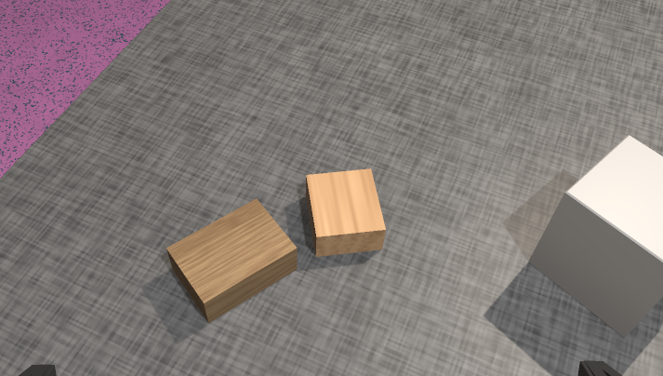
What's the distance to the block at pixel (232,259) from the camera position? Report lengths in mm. 326
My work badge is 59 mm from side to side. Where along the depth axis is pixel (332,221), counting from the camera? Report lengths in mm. 344
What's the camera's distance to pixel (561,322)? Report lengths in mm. 336
